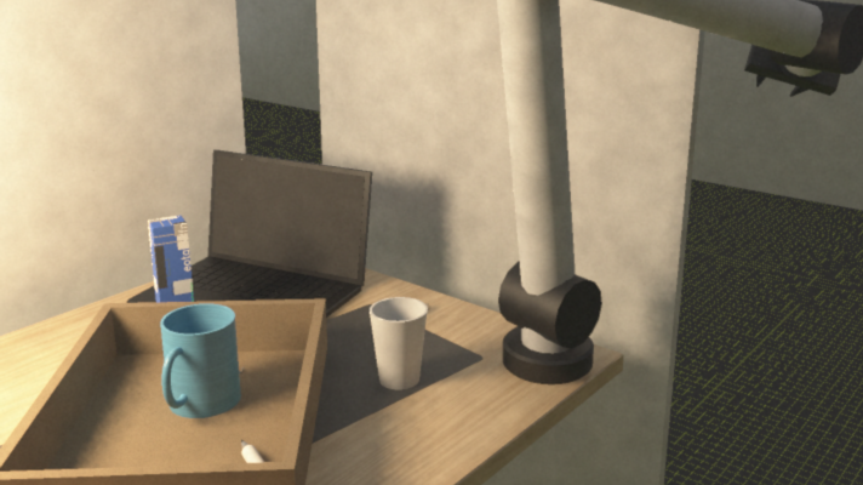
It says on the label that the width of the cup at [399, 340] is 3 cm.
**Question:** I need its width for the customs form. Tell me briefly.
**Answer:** The cup at [399, 340] has a width of 3 cm.

